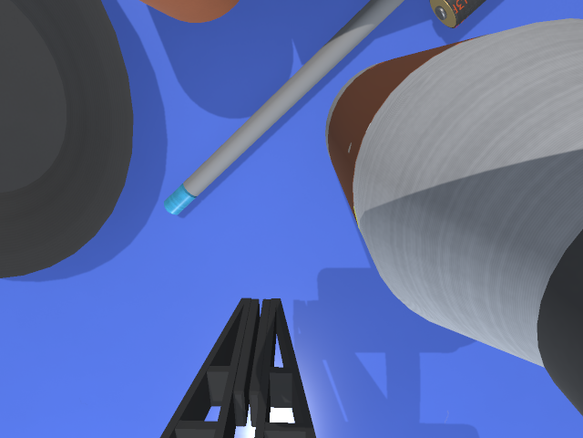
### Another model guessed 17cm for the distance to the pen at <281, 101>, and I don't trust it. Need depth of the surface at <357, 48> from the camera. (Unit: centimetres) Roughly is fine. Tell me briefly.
It's about 13cm away.

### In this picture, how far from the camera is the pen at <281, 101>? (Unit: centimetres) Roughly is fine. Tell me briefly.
Roughly 13cm.

